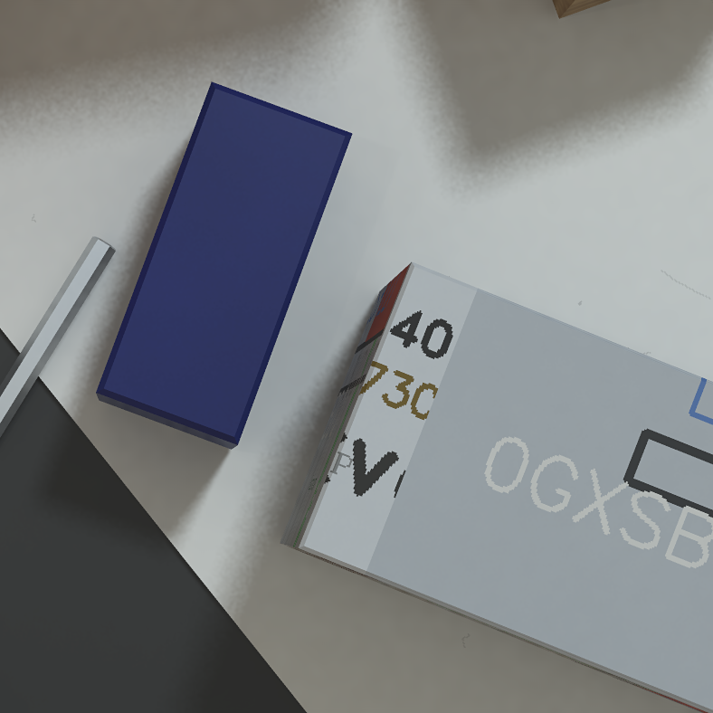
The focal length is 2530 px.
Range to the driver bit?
56.8 cm.

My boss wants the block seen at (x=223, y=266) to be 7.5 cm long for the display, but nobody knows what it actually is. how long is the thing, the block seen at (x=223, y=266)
7.1 cm.

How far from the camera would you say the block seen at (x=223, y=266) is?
53.3 cm.

